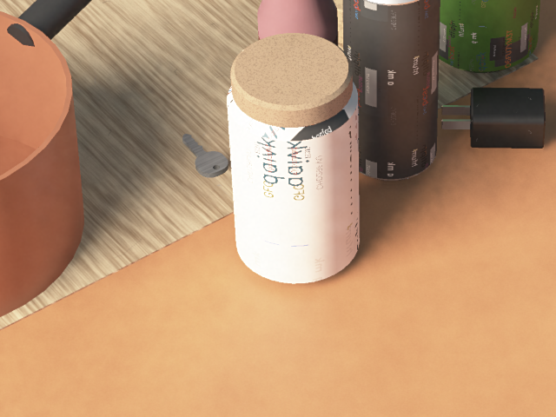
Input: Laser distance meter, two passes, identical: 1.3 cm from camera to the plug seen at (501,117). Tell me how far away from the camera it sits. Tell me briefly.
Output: That 1.3 cm doesn't fit this picture. I'd estimate 121.4 cm.
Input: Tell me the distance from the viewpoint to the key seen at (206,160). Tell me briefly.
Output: Close to 122.4 cm.
